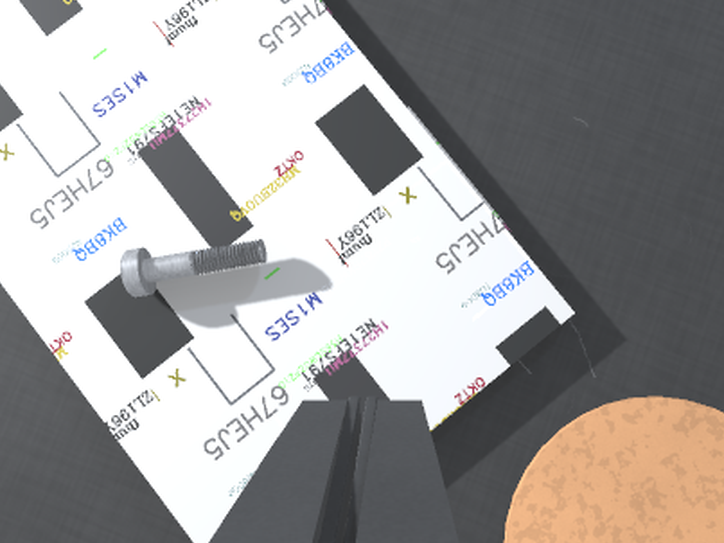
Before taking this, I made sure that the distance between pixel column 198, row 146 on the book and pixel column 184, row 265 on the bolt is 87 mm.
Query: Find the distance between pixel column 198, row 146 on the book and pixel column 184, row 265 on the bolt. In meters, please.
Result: The straight-line distance between pixel column 198, row 146 on the book and pixel column 184, row 265 on the bolt is 0.087 m.
